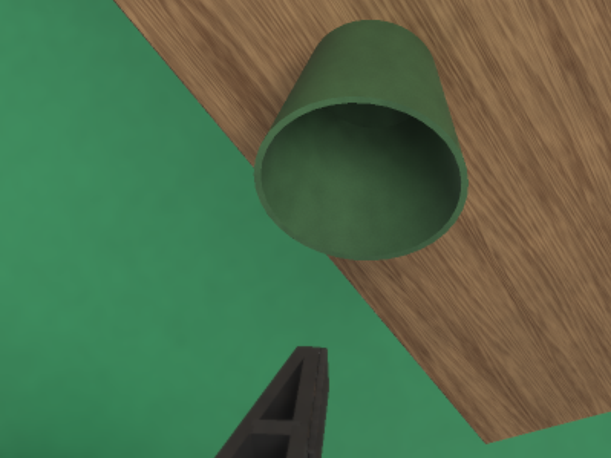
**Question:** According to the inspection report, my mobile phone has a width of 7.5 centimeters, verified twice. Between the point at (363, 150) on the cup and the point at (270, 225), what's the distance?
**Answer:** around 102.7 centimeters

